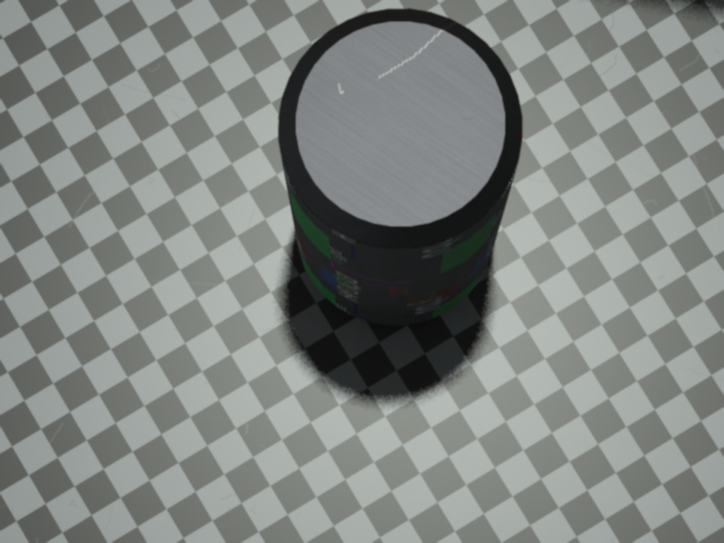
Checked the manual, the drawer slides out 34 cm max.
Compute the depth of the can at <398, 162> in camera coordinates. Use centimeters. 52.7
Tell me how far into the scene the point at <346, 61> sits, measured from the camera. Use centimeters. 53.1
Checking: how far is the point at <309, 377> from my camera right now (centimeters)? 65.5
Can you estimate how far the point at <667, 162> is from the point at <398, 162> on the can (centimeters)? 15.5
